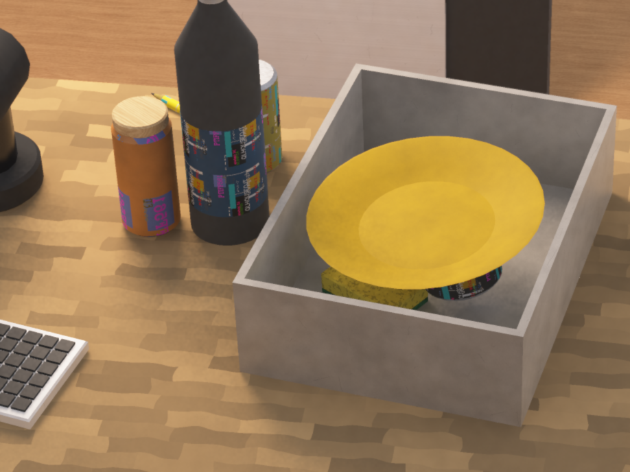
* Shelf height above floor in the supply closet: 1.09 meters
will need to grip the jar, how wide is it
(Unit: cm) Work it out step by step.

Depth ≈ 252.2 cm
Opposite edges: (116, 169), (175, 163)
Size in the image = √((175 - 116)² + (169 - 163)²) = 59 px
Focal length ≈ 2330 px
Actual size = depth · size in the image / focal length = 252.2 · 59 / 2330 = 6.4 cm
